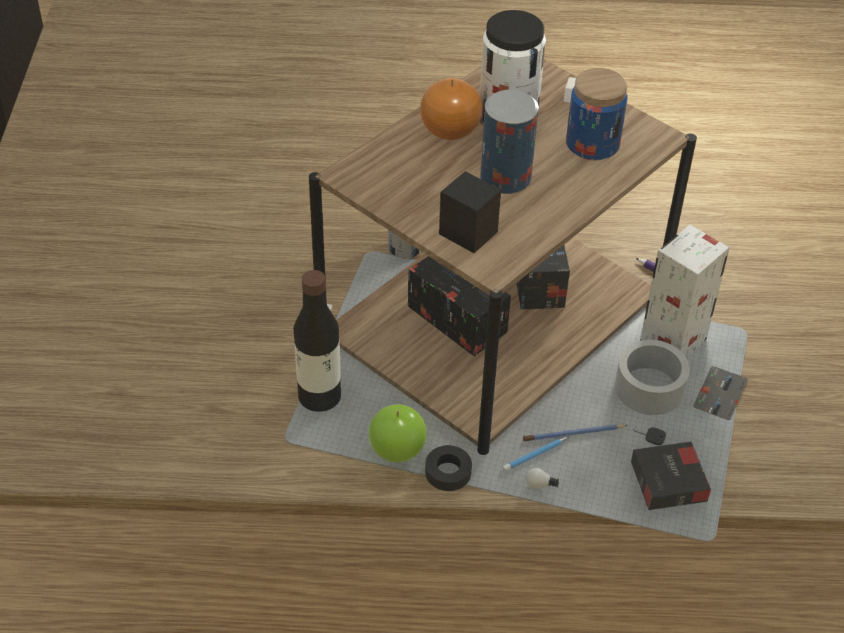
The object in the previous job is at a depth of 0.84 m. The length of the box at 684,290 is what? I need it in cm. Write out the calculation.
Distance from the camera ≈ 191.4 cm
Edges: (670, 343), (698, 229)
Size in the image = √((698 − 670)² + (343 − 229)²) = 117 px
Focal length ≈ 1370 px
Real size = distance from the camera × size in the image ÷ focal length = 191.4 × 117 ÷ 1370 = 16.3 cm
